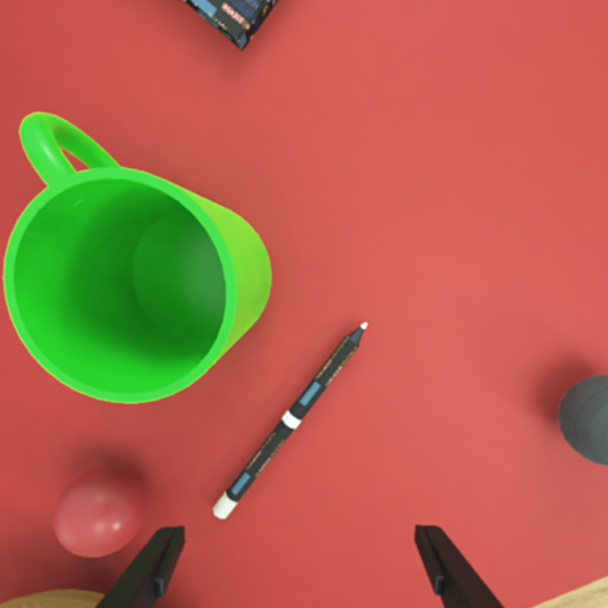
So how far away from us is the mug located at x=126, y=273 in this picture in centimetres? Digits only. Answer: 21.3
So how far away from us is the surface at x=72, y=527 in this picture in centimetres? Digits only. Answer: 19.6
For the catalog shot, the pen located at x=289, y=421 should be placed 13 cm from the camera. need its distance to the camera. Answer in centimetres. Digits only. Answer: 22.1
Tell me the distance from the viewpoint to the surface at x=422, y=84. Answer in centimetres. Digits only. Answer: 20.9
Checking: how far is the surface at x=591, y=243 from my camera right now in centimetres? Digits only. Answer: 21.3
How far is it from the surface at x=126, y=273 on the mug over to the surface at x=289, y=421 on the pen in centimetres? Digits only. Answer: 10.9
